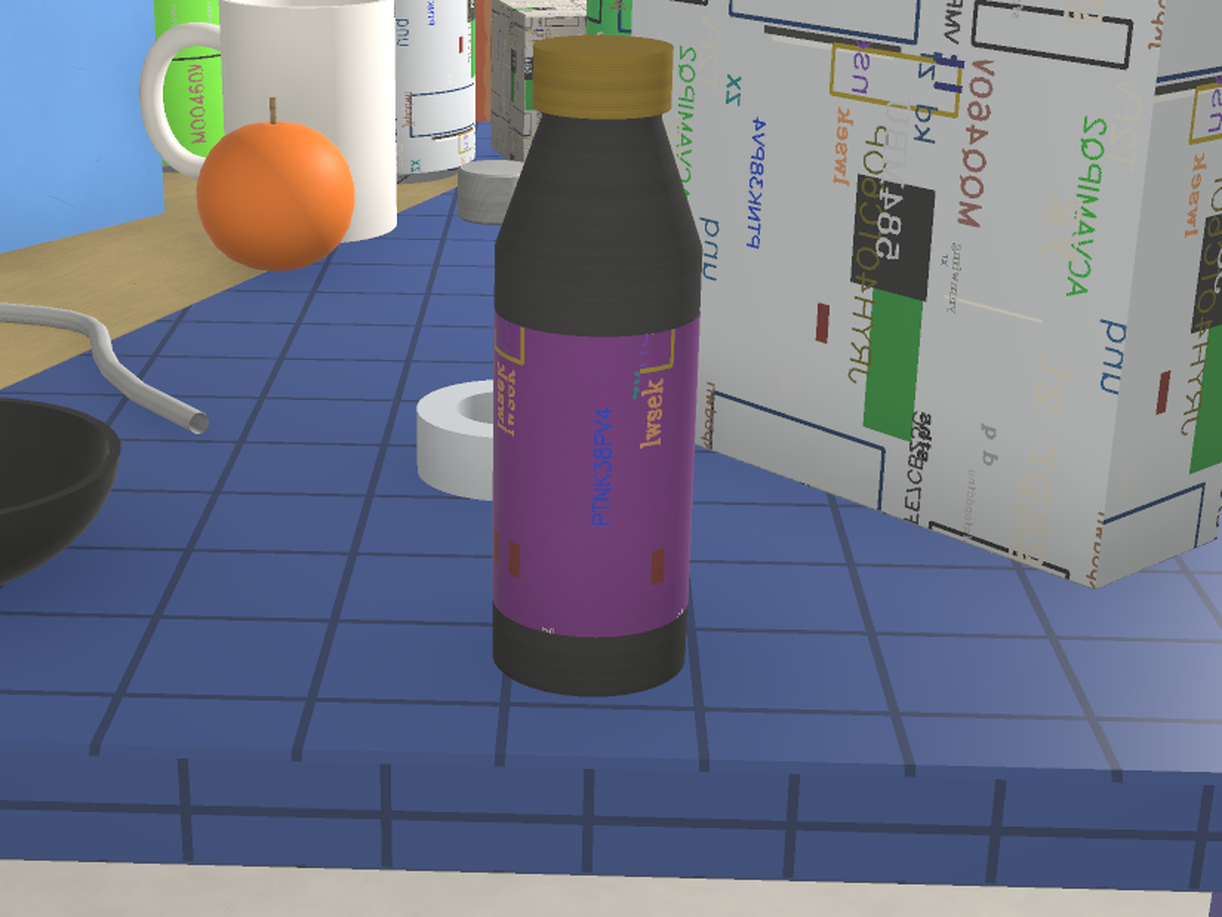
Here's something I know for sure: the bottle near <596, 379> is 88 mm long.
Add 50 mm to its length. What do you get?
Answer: That would be 138 mm.
